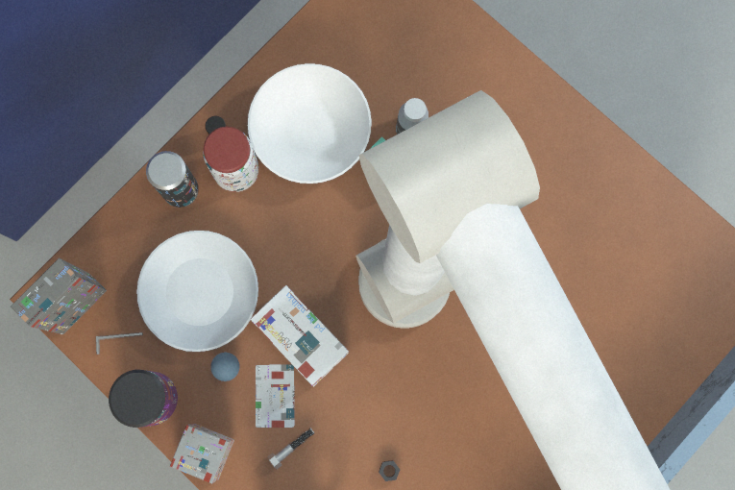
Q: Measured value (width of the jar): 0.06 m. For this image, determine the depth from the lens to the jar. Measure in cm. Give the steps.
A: Actual size ~ 6.0 cm (from the question)
Edges: (210, 169), (252, 148)
Apparent size = sqrt((252 - 210)**2 + (169 - 148)**2) = 47 px
Focal length ~ 1030 px
Distance = focal length * actual size / apparent size = 1030 * 6.0 / 47 = 131.5 cm
